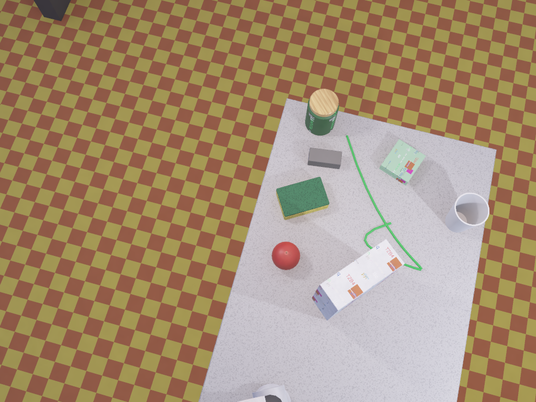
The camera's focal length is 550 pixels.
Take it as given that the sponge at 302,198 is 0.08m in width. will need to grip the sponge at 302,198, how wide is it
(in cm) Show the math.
True size = 8.0 cm (as stated)
No estimate is needed, so the answer is 8.0 cm.
